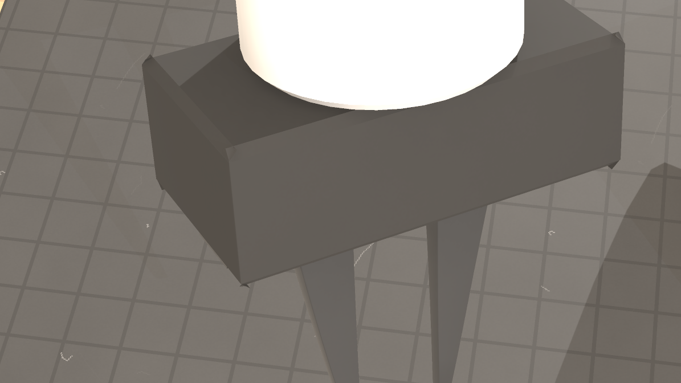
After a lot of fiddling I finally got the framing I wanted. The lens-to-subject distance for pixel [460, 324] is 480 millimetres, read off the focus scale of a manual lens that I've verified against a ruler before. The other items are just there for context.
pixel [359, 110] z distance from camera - 401 millimetres
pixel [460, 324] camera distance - 480 millimetres
